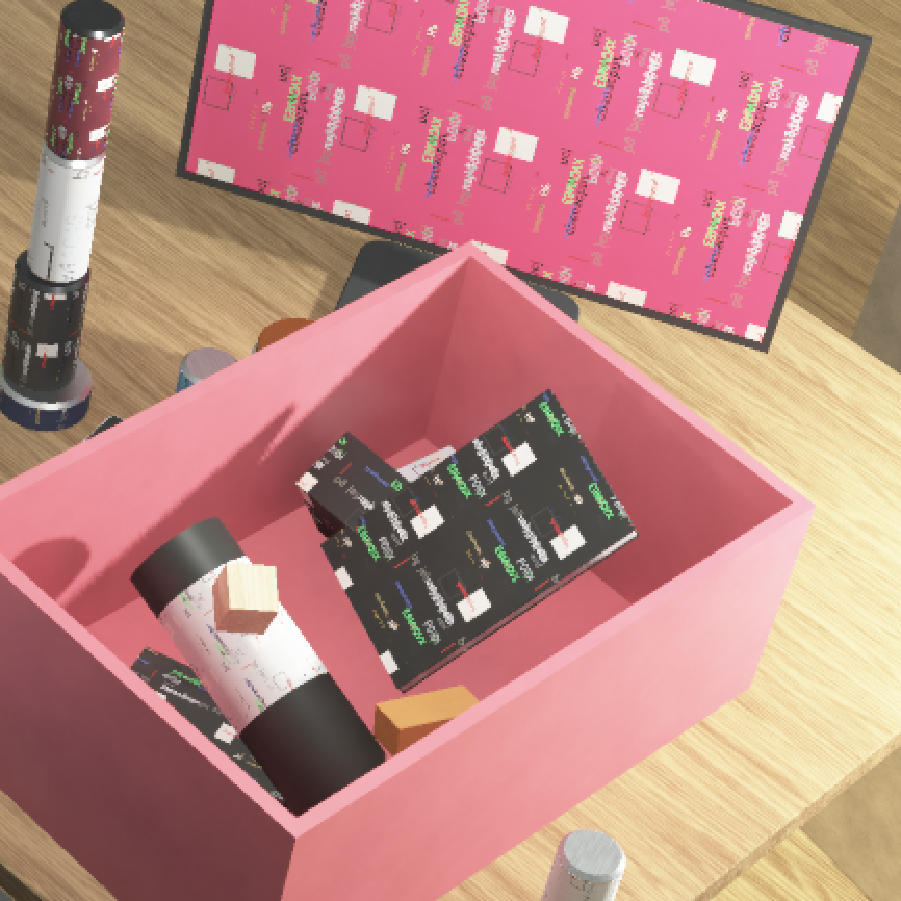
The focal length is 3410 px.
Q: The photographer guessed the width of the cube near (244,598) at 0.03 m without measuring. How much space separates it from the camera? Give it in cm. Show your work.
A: Real span ≈ 5.1 cm
Opposite edges: (213, 598), (277, 598)
Span in pixels = 277 - 213 = 64 px
Depth = focal length × real span / span in pixels = 3410 × 5.1 / 64 = 271.7 cm
